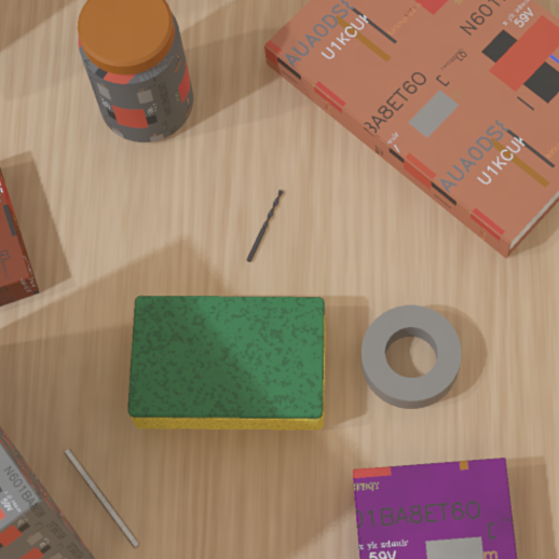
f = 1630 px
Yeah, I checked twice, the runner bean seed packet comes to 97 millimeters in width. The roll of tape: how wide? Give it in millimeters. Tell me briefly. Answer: The width of the roll of tape is 59 millimetres.
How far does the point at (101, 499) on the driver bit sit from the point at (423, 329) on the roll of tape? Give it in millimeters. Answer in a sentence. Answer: Measured point to point, the point at (423, 329) on the roll of tape and the point at (101, 499) on the driver bit are 217 millimetres apart.
